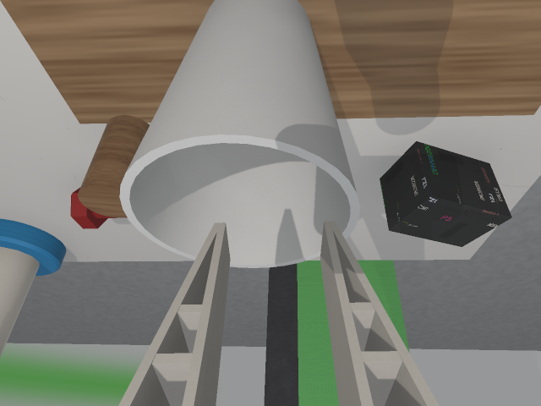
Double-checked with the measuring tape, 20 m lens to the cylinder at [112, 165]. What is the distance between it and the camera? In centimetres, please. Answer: About 20.5 cm, going by the photo. Is 20 m a typo?
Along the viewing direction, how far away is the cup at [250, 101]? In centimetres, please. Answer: I'd estimate 10 cm.
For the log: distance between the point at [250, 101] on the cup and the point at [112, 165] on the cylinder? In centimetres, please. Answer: roughly 13.5 cm
